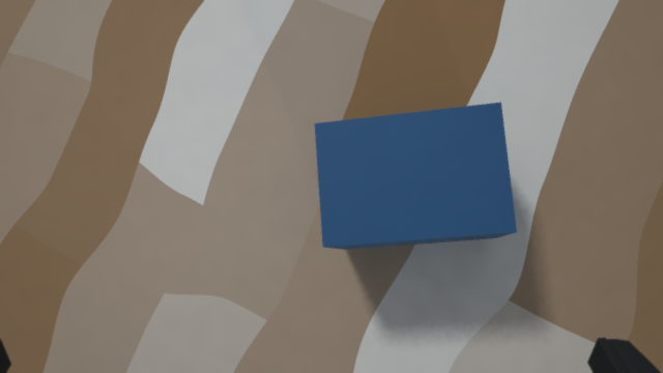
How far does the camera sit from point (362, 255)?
About 22.9 cm.
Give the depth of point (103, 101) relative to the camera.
About 26 cm.
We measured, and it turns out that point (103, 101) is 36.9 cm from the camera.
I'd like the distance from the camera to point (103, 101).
36.9 cm.
